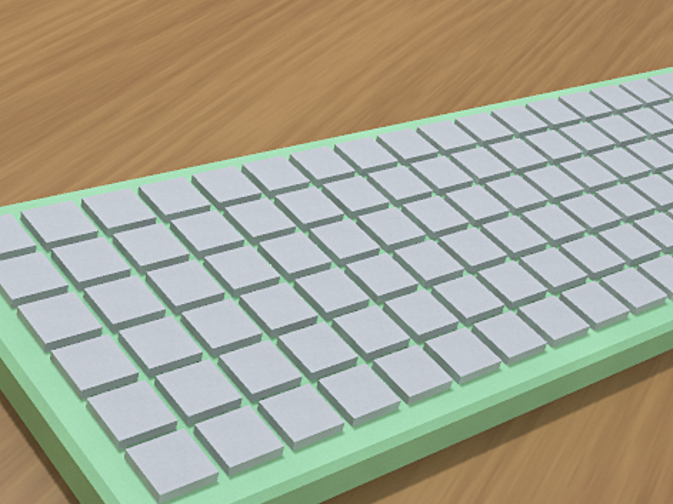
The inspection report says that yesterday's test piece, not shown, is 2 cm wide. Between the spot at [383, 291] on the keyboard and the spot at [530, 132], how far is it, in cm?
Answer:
13.1
